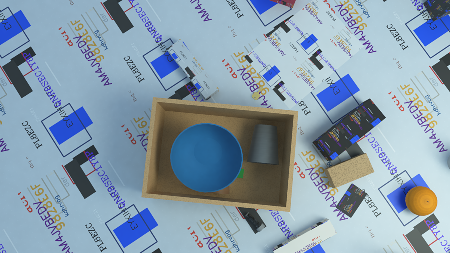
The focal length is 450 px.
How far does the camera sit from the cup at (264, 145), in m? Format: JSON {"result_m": 1.25}
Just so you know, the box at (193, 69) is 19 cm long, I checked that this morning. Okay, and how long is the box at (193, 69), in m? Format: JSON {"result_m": 0.19}
